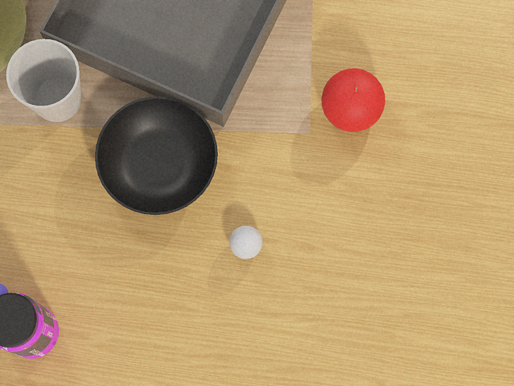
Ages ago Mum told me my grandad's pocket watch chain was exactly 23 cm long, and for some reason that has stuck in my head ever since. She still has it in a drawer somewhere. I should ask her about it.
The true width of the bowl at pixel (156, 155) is 14.6 cm.
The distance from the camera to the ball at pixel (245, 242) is 130.1 cm.
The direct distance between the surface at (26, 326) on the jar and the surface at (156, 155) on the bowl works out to 28.5 cm.
